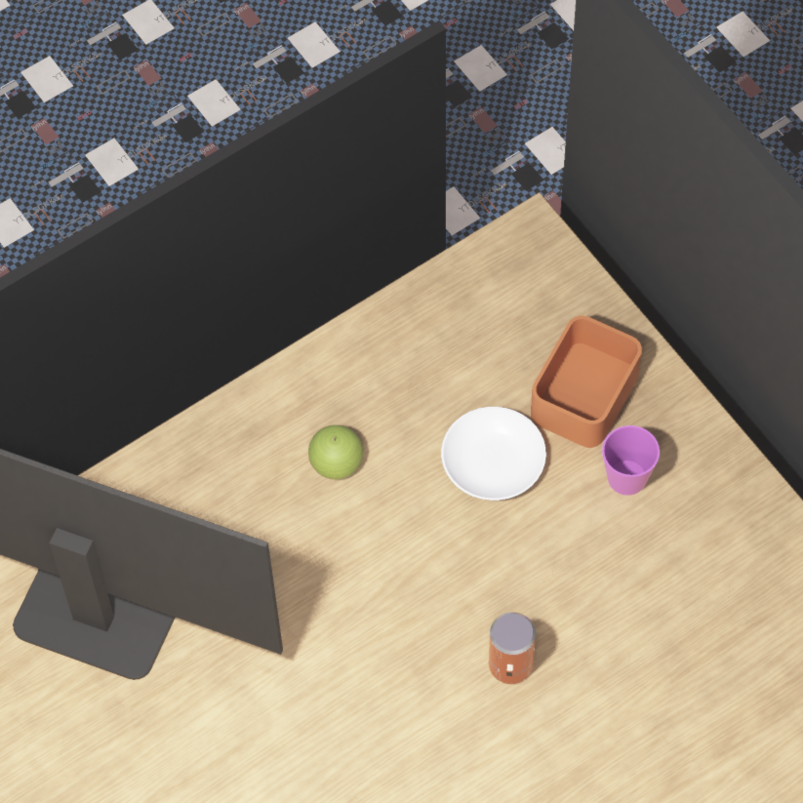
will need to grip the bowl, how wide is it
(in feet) Approximately 0.5 feet
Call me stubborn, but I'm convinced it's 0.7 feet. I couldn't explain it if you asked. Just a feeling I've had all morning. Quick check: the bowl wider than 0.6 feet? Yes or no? No
